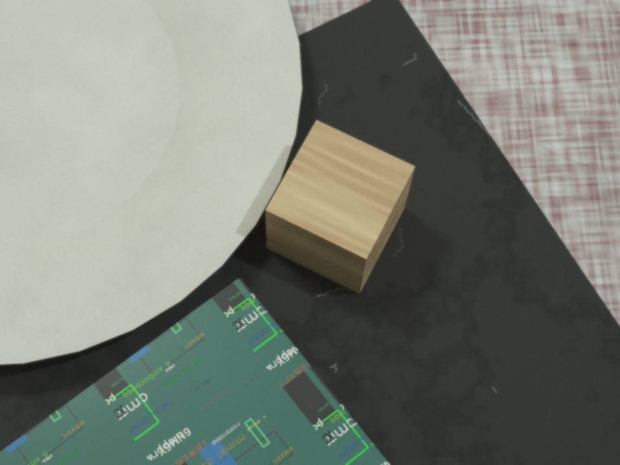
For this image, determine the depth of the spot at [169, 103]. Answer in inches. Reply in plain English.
I'd estimate 19.4 inches.

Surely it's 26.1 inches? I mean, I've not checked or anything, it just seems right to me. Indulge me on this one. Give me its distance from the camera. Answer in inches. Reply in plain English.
Somewhere near 19.4 inches.

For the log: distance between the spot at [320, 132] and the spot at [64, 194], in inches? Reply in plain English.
My estimate is 4.4 inches.

